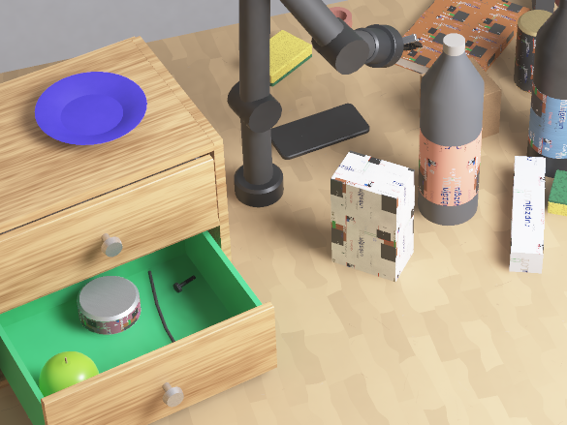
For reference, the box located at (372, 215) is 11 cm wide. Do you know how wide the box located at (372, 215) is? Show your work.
Physical size ≈ 11.0 cm (from the question)
So the width is 11.0 cm.
